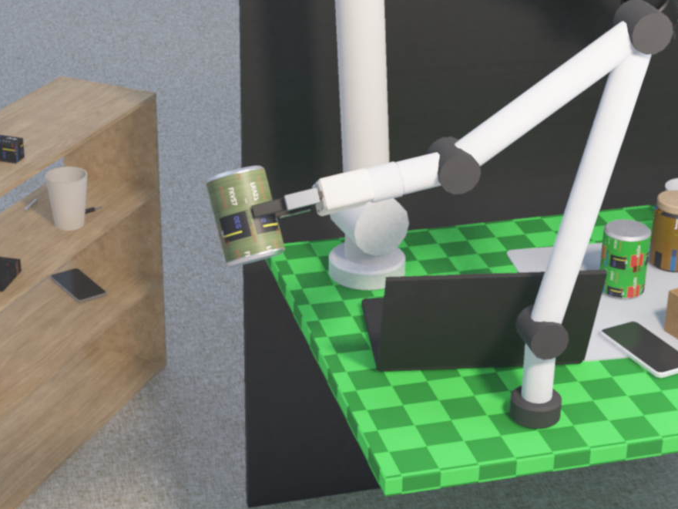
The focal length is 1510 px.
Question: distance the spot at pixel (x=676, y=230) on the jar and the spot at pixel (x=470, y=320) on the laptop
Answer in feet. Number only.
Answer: 1.7

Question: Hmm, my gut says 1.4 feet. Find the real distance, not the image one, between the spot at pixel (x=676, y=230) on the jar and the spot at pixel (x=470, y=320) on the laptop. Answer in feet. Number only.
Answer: 1.7

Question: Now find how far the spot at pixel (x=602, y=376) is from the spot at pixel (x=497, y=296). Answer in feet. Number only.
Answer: 0.7

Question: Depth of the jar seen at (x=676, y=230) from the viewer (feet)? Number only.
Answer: 8.1

